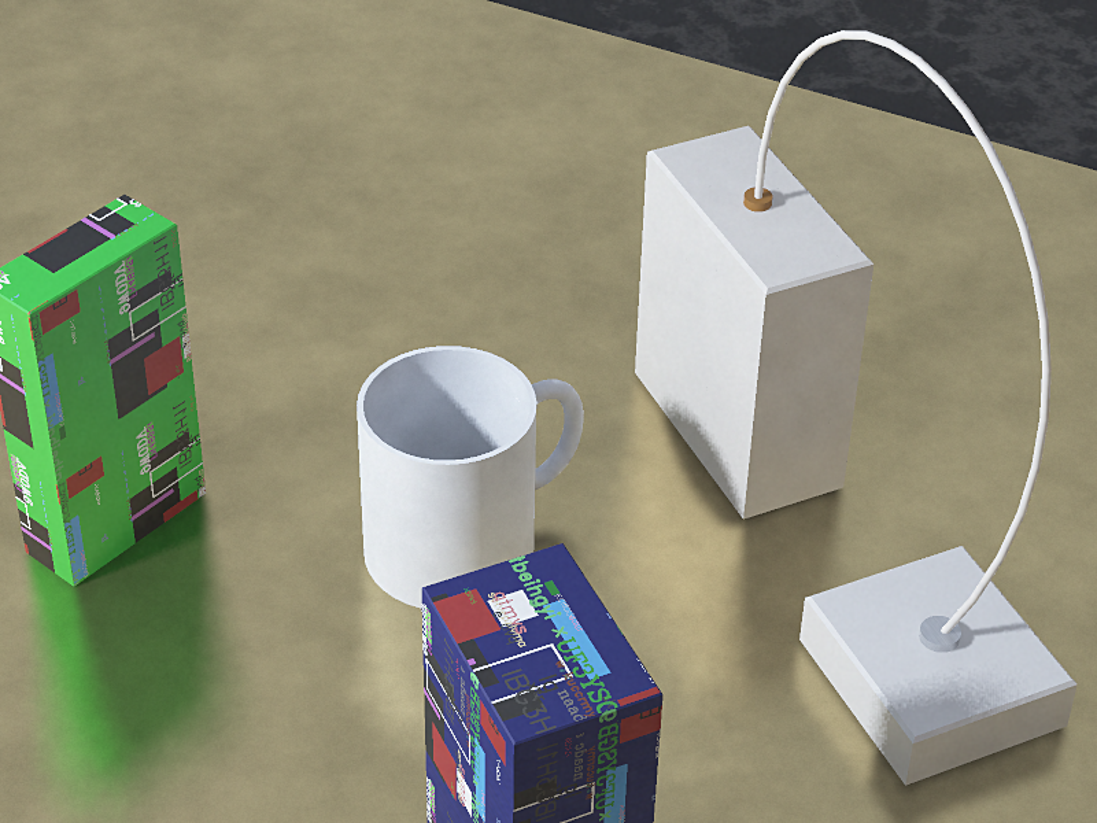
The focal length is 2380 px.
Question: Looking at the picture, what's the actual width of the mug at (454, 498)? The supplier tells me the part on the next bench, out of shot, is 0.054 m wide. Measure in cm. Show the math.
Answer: Depth ≈ 116.7 cm
Endpoints: (360, 444), (534, 511)
Size in the image = √((534 − 360)² + (511 − 444)²) = 186 px
True size = depth × size in the image ÷ focal length = 116.7 × 186 ÷ 2380 = 9.1 cm
